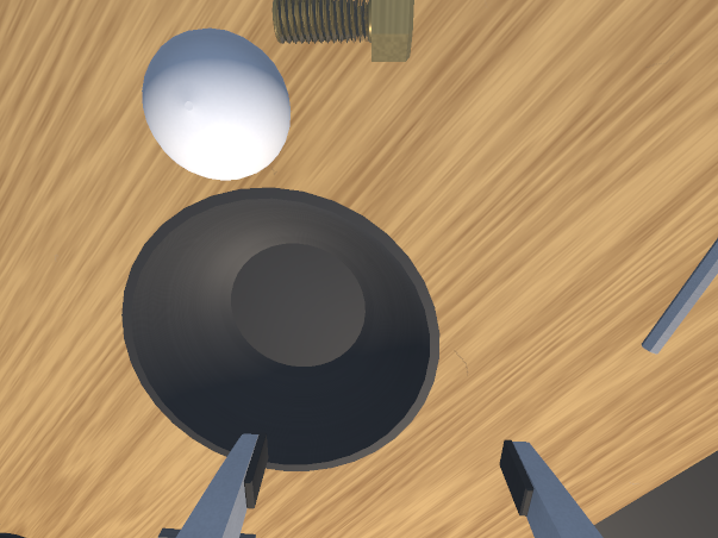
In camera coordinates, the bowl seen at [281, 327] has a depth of 0.16 m.
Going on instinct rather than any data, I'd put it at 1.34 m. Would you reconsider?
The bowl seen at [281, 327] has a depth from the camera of 0.16 m.
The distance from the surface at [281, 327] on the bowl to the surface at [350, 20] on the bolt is 0.11 m.
